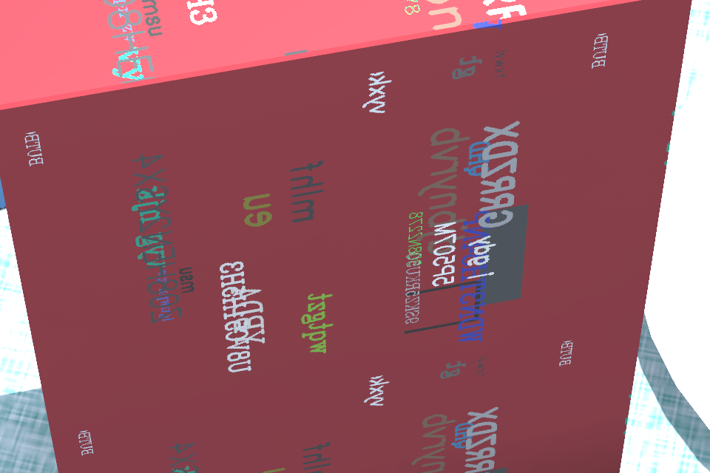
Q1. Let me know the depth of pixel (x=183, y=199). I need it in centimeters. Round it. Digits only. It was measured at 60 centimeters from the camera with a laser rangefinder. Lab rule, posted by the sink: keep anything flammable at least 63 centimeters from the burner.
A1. 60

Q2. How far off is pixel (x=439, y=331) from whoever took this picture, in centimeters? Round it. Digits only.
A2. 67

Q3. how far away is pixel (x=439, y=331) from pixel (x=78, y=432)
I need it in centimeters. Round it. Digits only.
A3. 9

